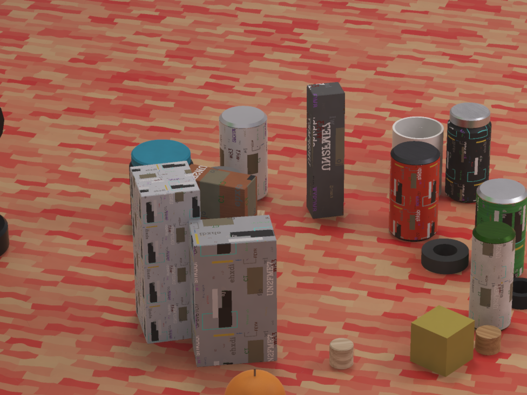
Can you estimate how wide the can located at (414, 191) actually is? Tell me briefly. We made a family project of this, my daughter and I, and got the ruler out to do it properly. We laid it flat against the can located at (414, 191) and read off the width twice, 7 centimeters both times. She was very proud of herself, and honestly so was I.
7 centimeters
